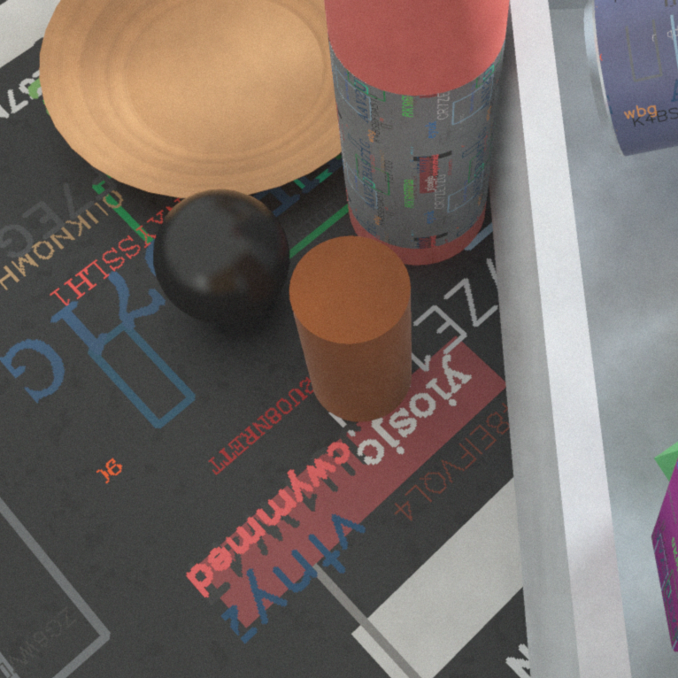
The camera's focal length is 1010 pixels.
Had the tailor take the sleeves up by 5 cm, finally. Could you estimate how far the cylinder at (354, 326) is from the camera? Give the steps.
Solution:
Physical span ≈ 4.1 cm
Endpoints: (298, 330), (410, 328)
Apparent span = √((410 - 298)² + (330 - 328)²) = 112 px
Depth = focal length · physical span / apparent span = 1010 · 4.1 / 112 = 37.0 cm
